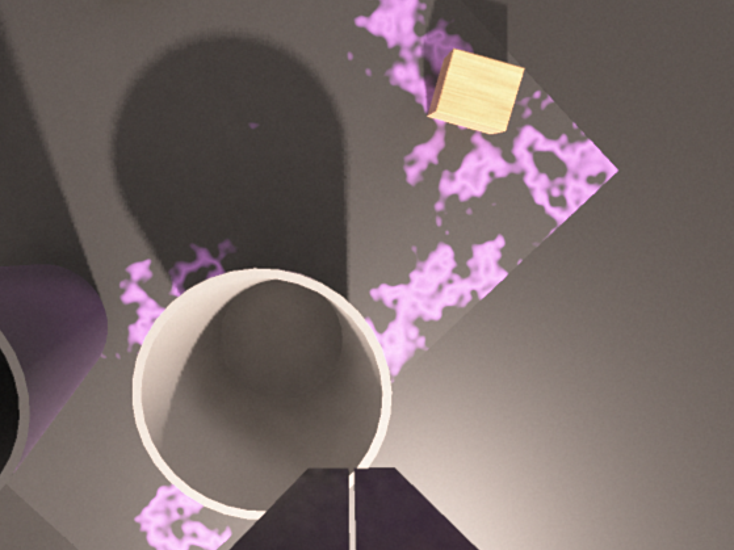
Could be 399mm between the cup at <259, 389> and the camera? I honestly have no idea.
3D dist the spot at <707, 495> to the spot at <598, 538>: 54mm
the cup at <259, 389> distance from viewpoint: 331mm
